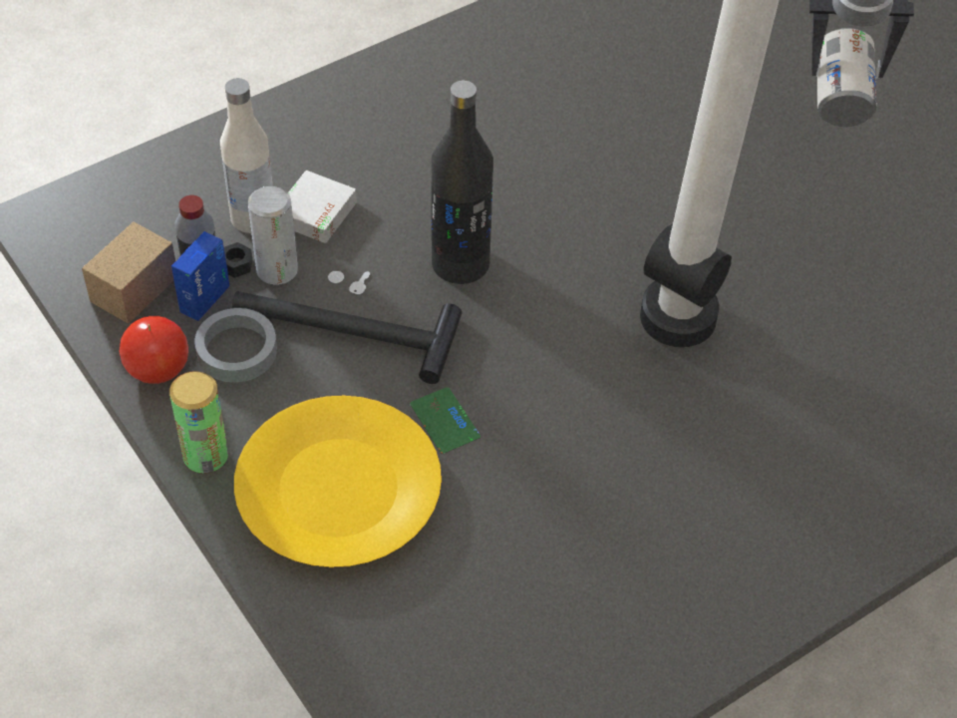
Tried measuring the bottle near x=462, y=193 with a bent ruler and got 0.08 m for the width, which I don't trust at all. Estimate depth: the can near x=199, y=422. 1.89 m.
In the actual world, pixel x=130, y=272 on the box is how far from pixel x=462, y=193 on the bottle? 0.42 m.
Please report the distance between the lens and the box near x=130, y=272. 2.07 m.
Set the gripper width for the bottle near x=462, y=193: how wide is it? 0.07 m.
